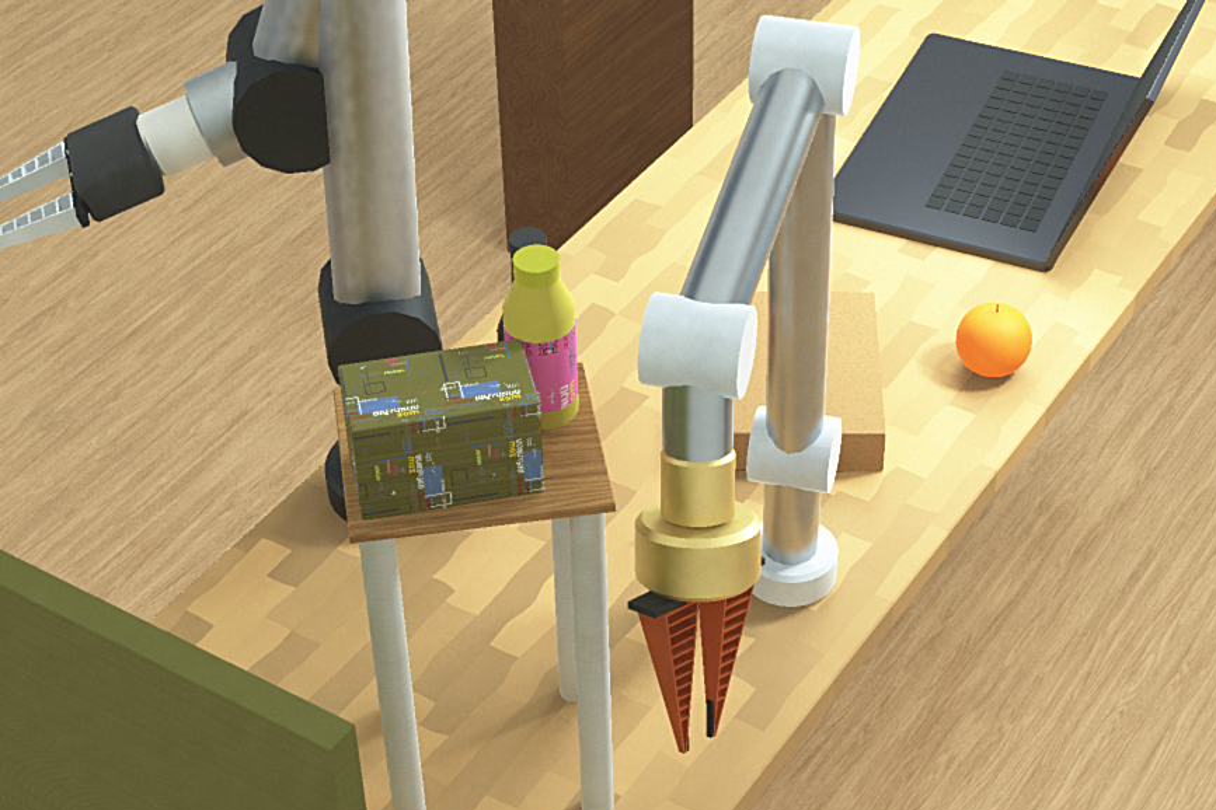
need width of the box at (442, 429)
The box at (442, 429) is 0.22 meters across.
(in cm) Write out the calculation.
Real size = 22.0 cm (as stated)
Answer: 22.0 cm
